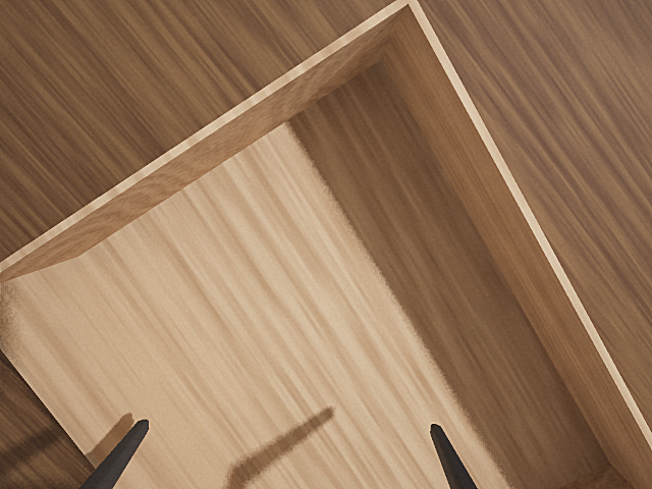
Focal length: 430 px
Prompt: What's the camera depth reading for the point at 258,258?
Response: 19.5 cm

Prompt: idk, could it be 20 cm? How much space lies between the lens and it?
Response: 19.5 cm

